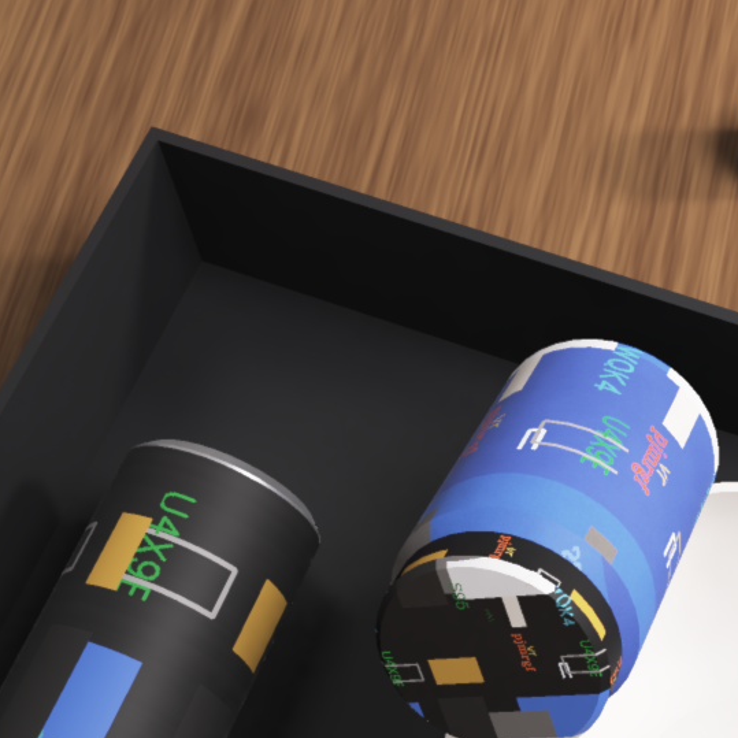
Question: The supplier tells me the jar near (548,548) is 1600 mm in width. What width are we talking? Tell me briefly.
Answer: It looks closer to 64 mm, so I'd double-check that 1600 mm.

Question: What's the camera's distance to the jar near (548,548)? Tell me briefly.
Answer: Depth: 502 mm.

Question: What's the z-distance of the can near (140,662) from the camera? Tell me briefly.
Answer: Somewhere near 583 mm.

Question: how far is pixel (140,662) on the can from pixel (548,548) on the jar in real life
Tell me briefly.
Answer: Looks like 150 mm.

